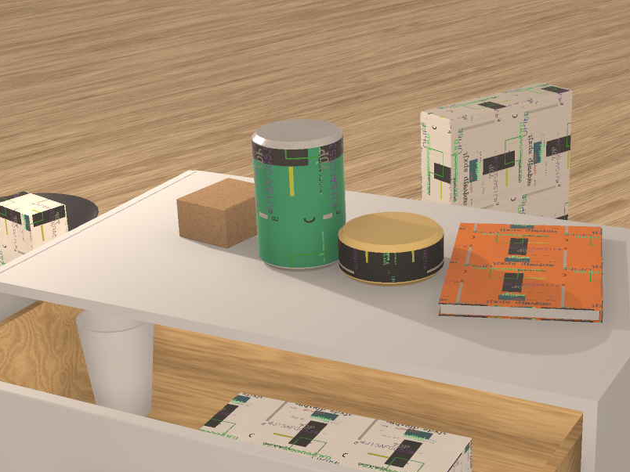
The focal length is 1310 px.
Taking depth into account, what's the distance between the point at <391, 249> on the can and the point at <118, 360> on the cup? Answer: 26.4 cm
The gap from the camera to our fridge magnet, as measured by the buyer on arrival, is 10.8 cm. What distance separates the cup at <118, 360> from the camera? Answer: 111.5 cm
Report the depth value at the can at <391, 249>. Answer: 101.4 cm
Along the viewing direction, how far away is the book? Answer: 101.4 cm
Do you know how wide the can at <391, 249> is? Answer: 8.2 cm
